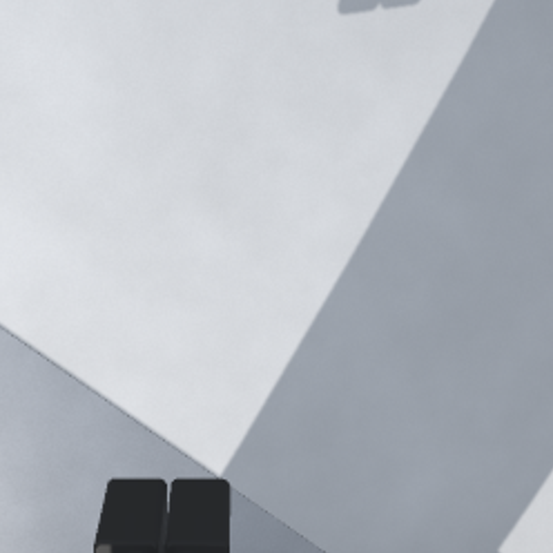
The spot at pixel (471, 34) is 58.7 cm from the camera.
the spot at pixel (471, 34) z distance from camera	58.7 cm
